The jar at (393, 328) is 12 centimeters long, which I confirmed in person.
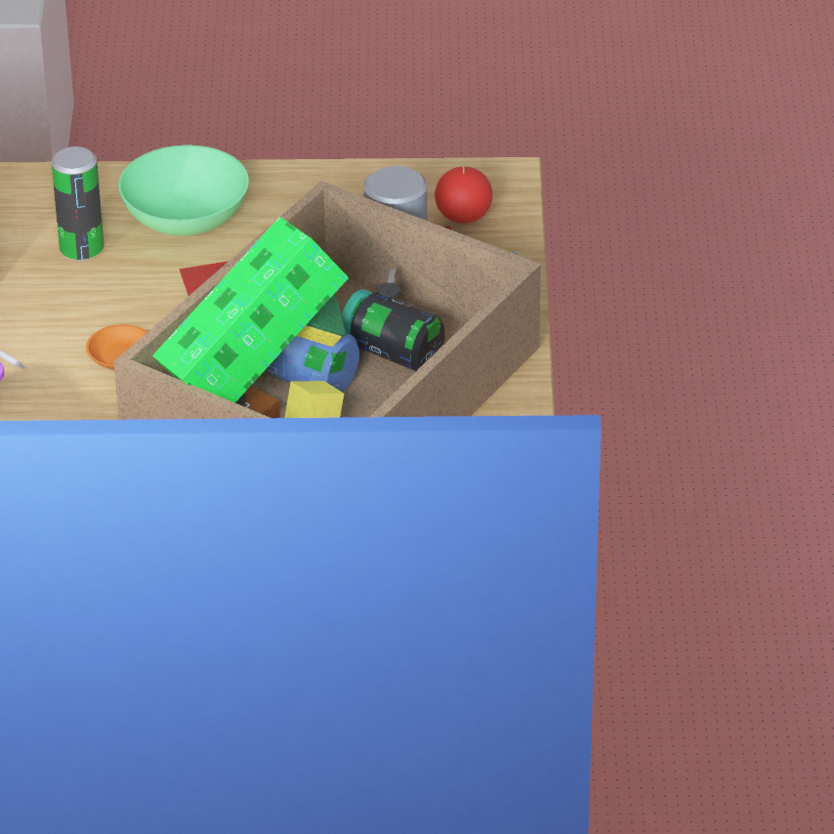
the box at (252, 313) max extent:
21 centimeters.
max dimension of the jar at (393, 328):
12 centimeters.
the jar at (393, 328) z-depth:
400 centimeters.
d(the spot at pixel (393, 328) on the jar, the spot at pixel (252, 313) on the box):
22 centimeters.
